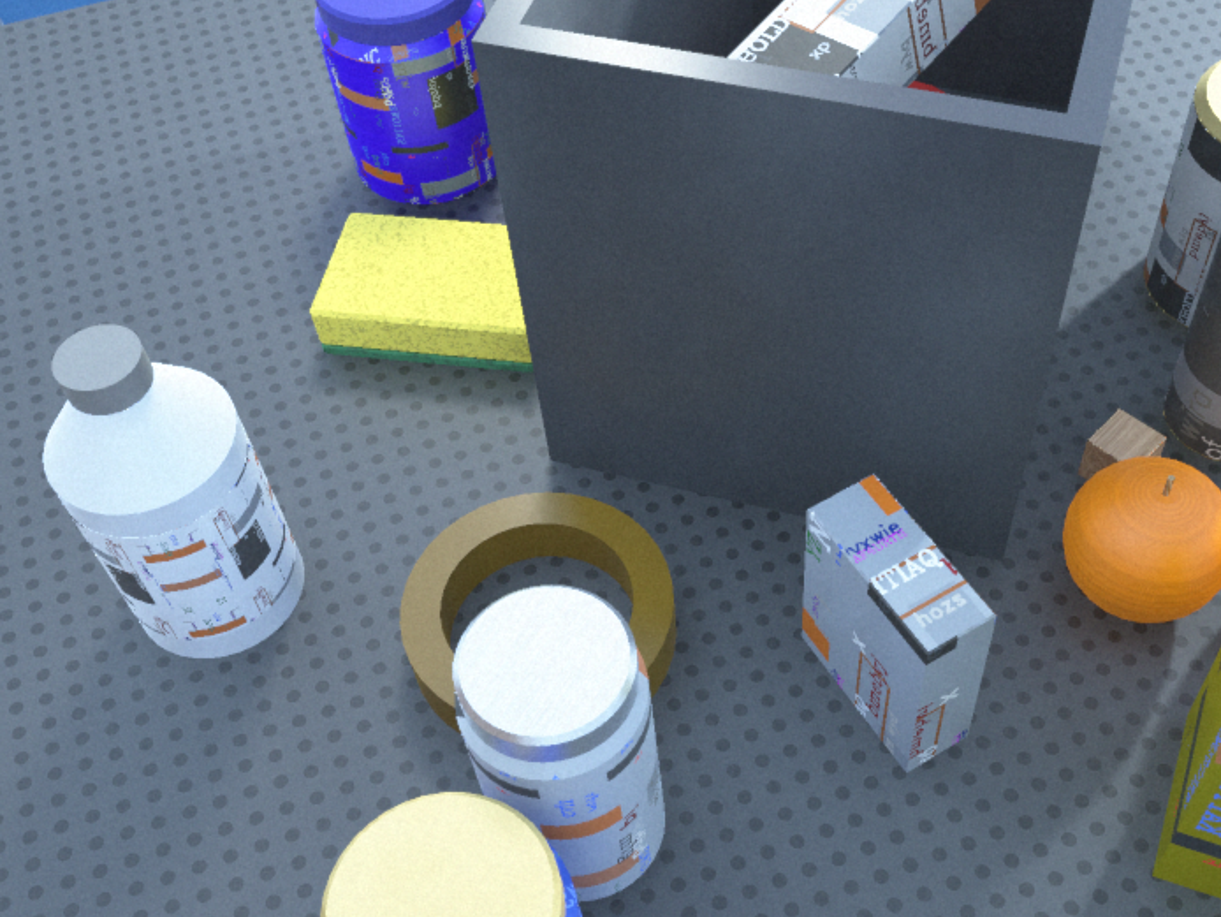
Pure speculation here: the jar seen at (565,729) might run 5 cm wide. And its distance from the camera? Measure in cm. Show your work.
True span ≈ 5.8 cm
Edges: (475, 772), (652, 713)
Apparent span = sqrt((652 - 475)^2 + (772 - 713)^2) = 187 px
Focal length ≈ 1490 px
Depth = focal length * true span / apparent span = 1490 * 5.8 / 187 = 46.2 cm
